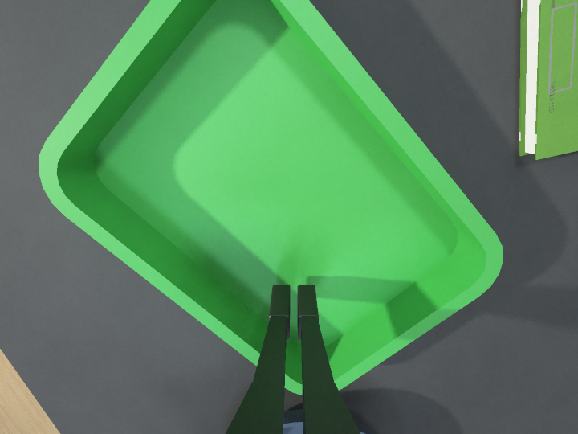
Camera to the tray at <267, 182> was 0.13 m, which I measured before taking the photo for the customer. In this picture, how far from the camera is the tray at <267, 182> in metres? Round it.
0.13
